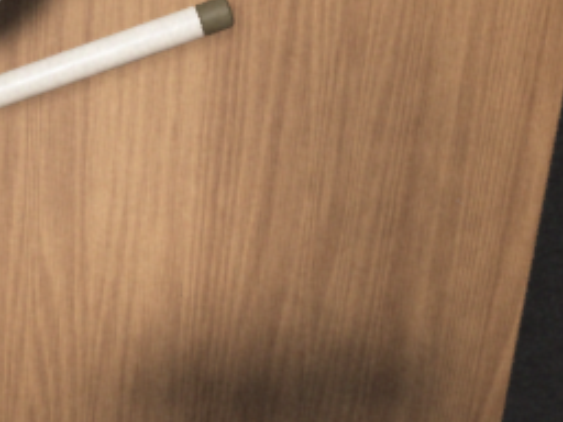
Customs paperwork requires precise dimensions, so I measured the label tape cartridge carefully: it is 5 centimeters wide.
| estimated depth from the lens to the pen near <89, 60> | 20.1 centimeters |
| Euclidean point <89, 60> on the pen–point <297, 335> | 12.9 centimeters |
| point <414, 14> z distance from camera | 22.5 centimeters |
